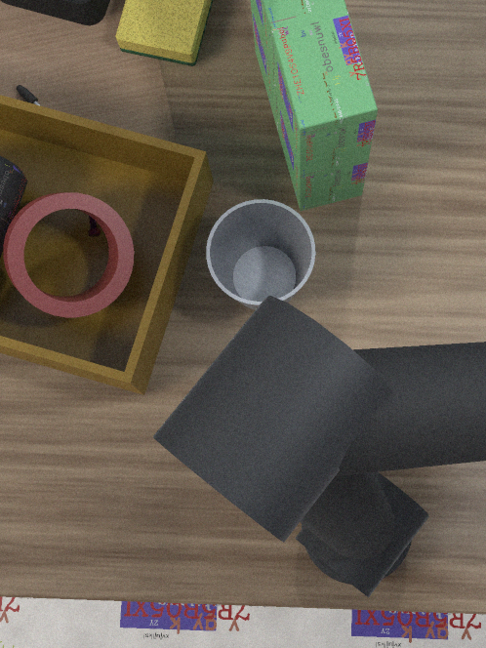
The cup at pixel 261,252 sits 90.8 cm from the camera.
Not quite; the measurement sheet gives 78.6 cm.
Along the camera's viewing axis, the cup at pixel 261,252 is 78.6 cm out.
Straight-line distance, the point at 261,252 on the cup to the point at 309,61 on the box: 18.5 cm.
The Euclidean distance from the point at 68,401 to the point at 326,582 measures 23 cm.
